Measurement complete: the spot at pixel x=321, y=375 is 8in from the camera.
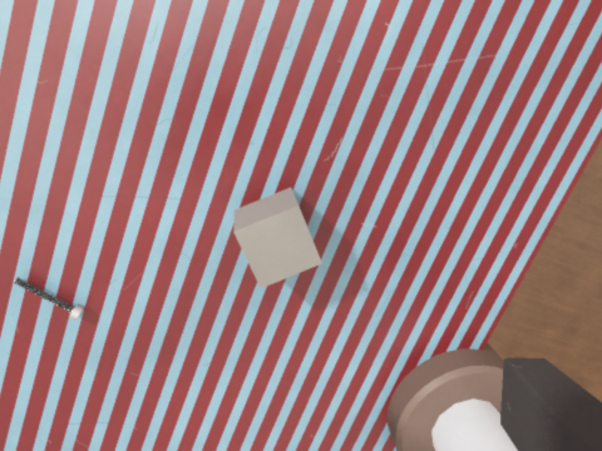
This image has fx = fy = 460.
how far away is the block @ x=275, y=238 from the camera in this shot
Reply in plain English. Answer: That's 6in.
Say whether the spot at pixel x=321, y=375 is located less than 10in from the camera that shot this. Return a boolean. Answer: True
